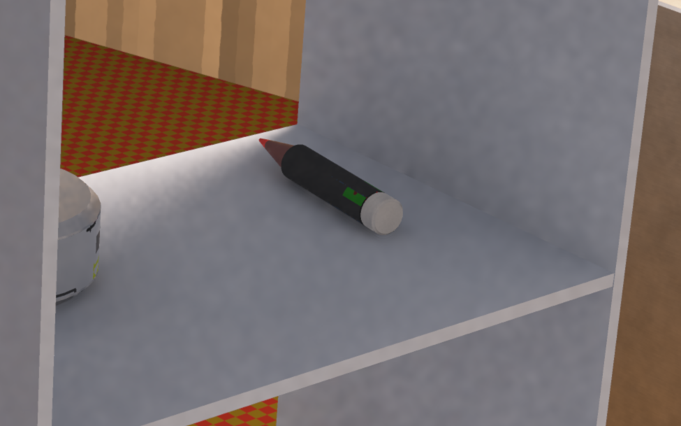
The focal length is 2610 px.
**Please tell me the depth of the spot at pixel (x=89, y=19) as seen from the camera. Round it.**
about 202 inches

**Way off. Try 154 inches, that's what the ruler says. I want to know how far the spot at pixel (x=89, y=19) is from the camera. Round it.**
154 inches

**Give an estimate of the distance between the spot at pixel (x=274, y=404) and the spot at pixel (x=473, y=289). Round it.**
about 81 inches

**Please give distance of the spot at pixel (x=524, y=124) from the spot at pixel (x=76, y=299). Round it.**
about 6 inches

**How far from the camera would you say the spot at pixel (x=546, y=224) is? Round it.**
about 33 inches

